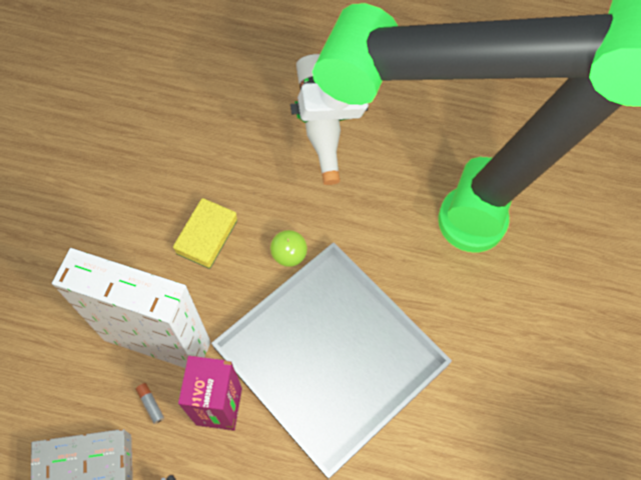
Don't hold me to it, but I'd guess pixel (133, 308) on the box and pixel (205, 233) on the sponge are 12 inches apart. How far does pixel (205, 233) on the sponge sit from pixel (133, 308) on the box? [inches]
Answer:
13.7 inches.
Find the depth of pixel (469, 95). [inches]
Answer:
60.1 inches.
